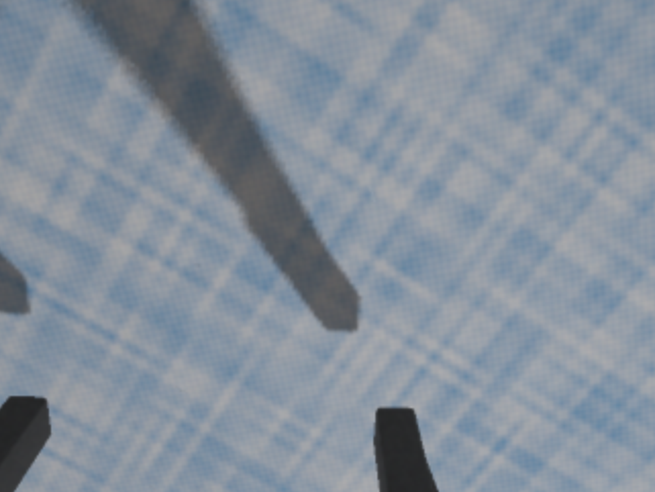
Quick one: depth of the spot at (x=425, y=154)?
~15.2 centimeters
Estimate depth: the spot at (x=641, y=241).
~15.8 centimeters
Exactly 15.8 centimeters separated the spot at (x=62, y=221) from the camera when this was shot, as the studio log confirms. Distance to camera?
15.8 centimeters
